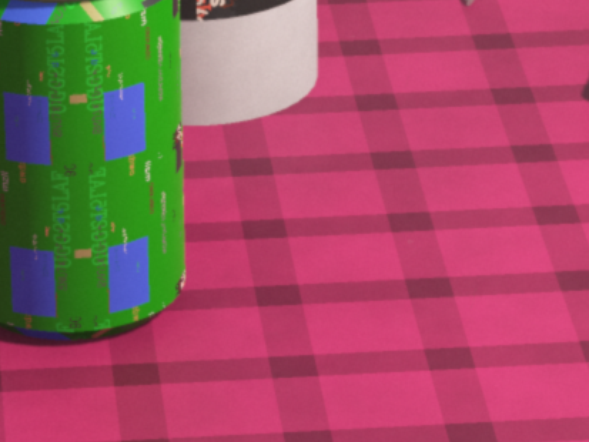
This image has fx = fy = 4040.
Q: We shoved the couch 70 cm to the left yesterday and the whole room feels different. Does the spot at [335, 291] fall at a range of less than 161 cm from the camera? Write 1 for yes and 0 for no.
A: 1
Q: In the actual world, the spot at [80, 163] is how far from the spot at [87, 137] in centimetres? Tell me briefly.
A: About 1 cm apart.
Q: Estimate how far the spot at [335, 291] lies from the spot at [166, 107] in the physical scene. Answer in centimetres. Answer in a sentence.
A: My estimate is 9 cm.
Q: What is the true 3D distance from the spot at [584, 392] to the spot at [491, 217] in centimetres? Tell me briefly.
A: Approximately 13 cm.
